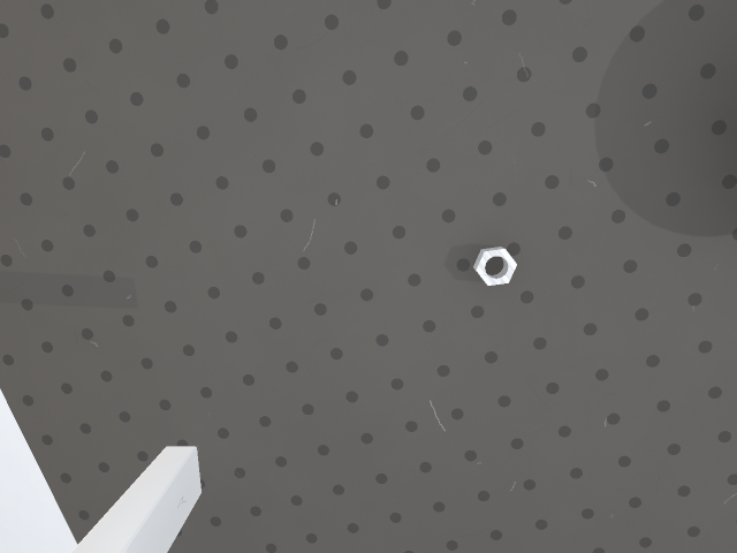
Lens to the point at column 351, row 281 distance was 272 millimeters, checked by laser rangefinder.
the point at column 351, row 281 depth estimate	272 millimeters.
